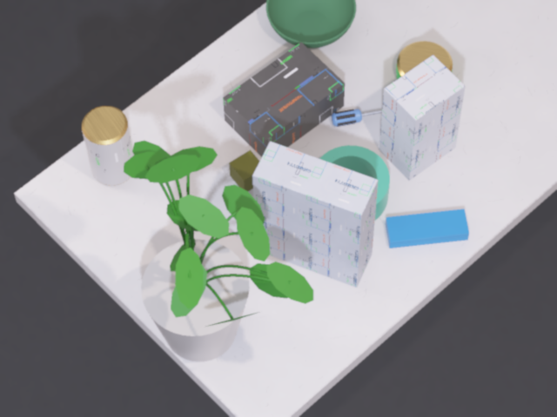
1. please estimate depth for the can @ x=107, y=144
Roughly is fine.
Looks like 2.3 m.
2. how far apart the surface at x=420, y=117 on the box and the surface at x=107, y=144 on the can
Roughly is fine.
Around 0.4 m, point to point.
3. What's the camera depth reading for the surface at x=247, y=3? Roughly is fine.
The depth is 3.3 m.
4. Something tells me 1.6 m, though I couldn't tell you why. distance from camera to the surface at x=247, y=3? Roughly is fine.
Estimated at 3.3 m.
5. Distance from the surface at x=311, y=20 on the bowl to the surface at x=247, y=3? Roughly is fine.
Roughly 0.9 m in a straight line.
